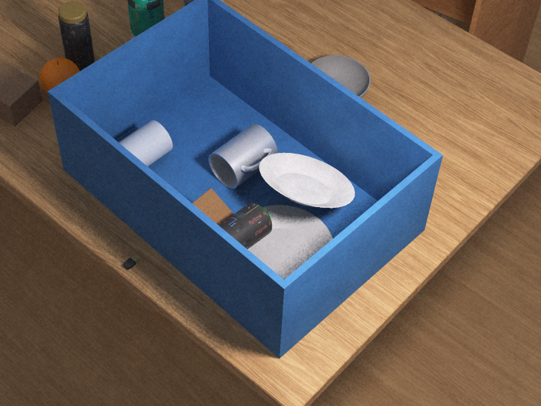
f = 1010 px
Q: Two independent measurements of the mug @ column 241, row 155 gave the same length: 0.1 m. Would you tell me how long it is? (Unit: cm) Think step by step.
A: Physical size ≈ 10.0 cm (your figure)
Answer: 10.0 cm
